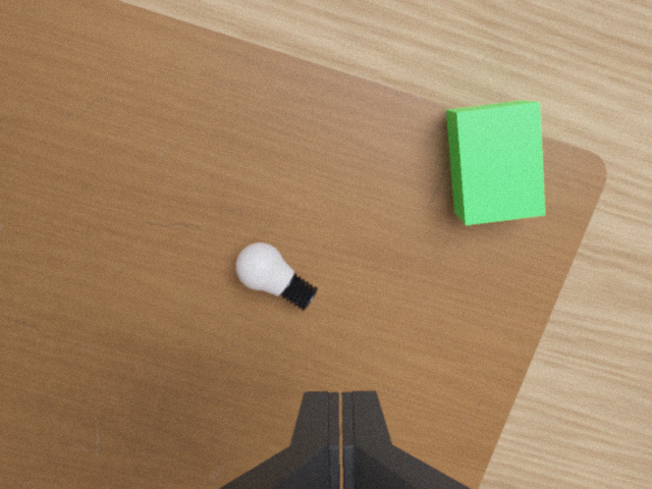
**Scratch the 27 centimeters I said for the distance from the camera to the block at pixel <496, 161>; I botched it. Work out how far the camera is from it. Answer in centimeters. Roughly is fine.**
23 centimeters.

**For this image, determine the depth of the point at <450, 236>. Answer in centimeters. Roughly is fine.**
26 centimeters.

